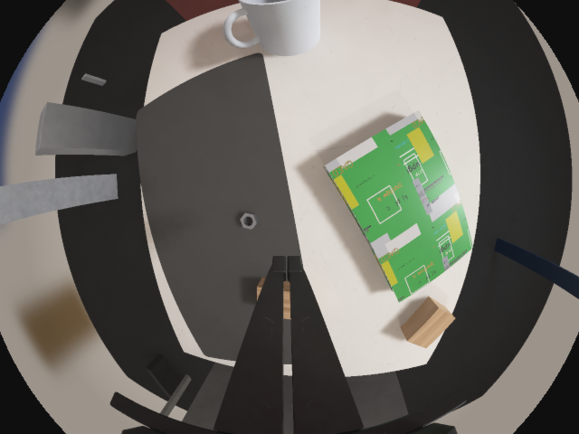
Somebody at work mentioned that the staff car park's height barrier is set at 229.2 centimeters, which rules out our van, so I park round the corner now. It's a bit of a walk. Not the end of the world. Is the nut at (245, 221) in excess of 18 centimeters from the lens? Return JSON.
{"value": true}
